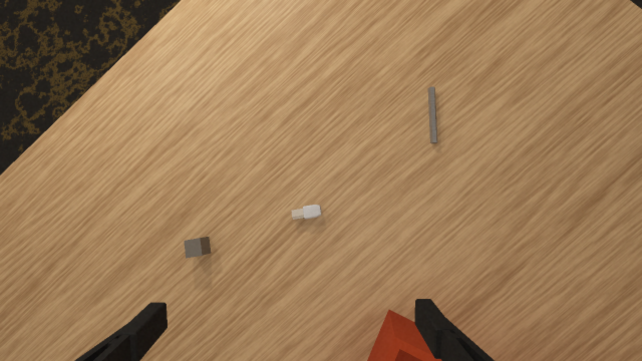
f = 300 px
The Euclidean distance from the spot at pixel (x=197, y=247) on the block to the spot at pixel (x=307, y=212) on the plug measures 14.4cm.
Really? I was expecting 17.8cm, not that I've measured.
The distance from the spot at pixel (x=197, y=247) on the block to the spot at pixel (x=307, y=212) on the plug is 14.4cm.
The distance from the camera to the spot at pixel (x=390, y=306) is 35.7cm.
